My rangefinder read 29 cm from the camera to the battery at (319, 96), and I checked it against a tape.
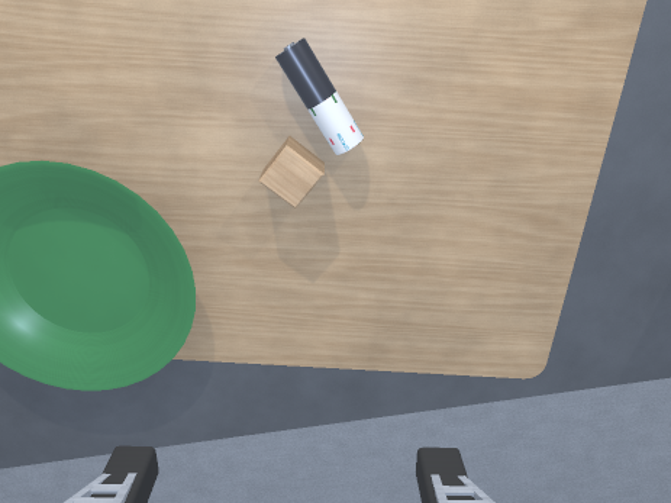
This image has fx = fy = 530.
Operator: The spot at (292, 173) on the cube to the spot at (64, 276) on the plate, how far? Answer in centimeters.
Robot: approx. 18 cm
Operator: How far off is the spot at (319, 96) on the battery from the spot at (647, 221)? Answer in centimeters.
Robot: approx. 22.7 cm
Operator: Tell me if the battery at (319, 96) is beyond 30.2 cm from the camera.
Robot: nope
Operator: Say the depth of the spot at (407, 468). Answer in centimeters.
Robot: approx. 163.1 cm
